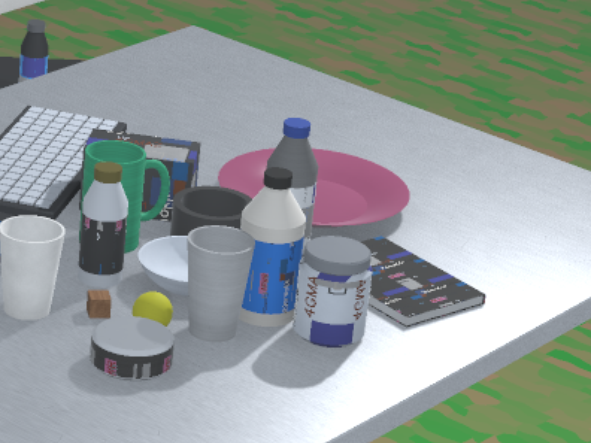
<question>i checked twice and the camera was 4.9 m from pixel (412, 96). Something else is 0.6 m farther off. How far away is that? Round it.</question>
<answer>Going by the figure you gave, it's 5.5 m.</answer>
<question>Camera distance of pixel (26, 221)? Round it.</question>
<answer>Depth: 2.3 m.</answer>
